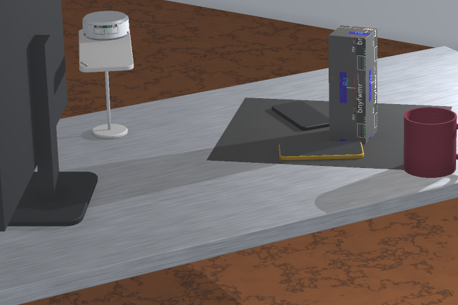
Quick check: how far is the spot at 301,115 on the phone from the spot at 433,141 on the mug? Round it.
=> About 38 centimetres.
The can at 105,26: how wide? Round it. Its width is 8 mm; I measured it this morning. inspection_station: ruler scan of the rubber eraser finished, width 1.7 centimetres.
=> 8 mm can't be right. It looks like about 8 centimetres.
